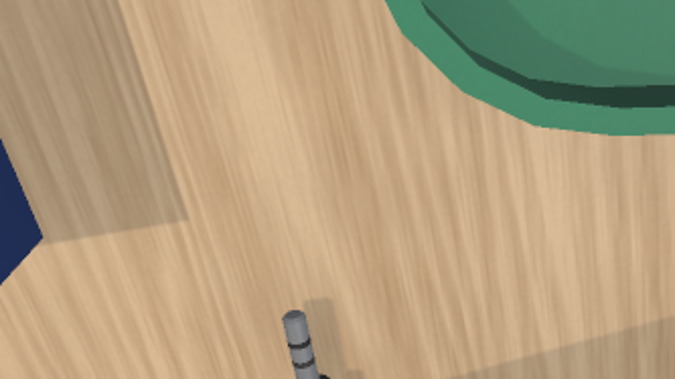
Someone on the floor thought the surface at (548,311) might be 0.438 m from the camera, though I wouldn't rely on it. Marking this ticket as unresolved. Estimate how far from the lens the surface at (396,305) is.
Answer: around 0.107 m
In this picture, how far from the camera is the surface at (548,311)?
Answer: around 0.107 m
